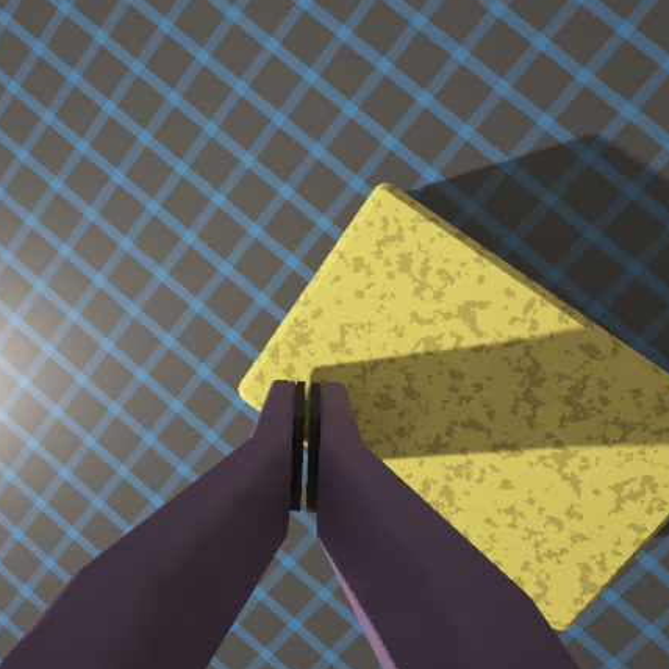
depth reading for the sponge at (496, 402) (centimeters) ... 13.4
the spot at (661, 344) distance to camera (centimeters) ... 16.7
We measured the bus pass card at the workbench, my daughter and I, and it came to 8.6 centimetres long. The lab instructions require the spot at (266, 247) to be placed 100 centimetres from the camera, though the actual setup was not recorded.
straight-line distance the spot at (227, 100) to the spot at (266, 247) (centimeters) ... 4.4
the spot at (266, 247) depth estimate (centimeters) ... 17.5
